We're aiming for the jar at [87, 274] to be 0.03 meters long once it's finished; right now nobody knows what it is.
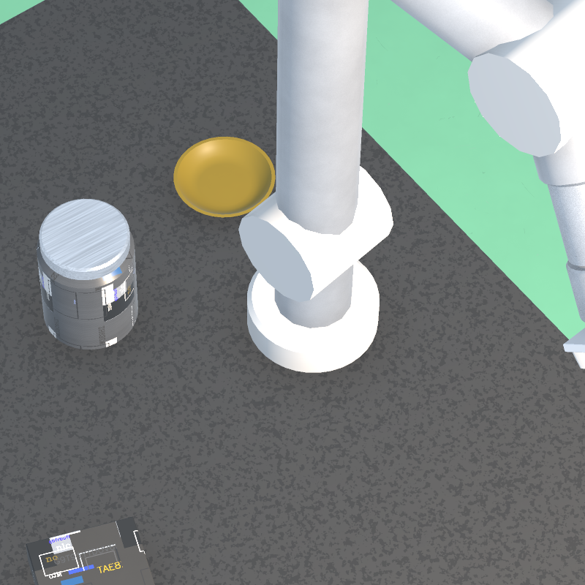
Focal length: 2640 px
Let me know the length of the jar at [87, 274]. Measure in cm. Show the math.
Depth ≈ 209.7 cm
Opposite edges: (81, 199), (93, 349)
Size in pixels = √((93 − 81)² + (349 − 199)²) = 150 px
Actual size = depth × size in pixels / focal length = 209.7 × 150 / 2640 = 11.9 cm
